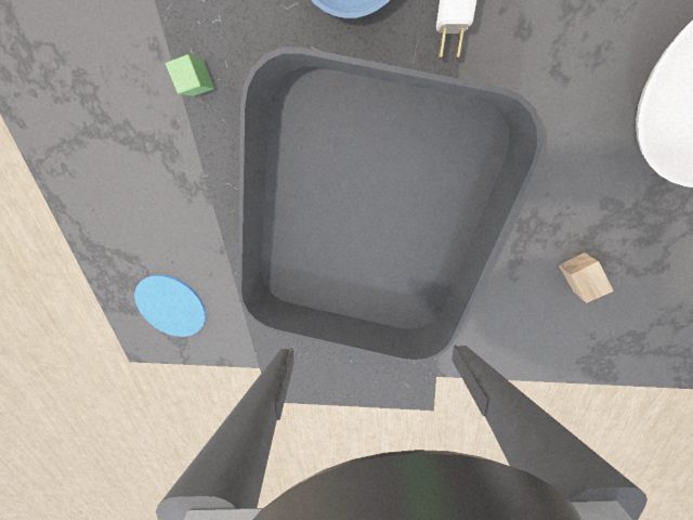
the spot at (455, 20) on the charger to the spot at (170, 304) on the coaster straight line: 17 in
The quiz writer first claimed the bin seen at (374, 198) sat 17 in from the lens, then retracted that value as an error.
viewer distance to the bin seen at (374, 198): 11 in
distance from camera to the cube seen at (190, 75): 9 in
